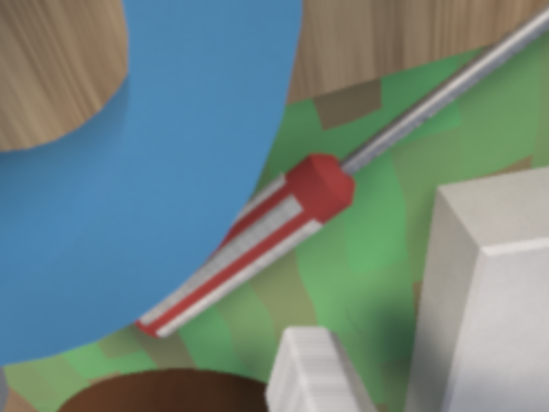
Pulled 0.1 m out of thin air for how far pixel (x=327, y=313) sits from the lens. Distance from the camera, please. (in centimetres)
14.9 cm
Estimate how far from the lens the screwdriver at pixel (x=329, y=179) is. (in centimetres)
10.4 cm
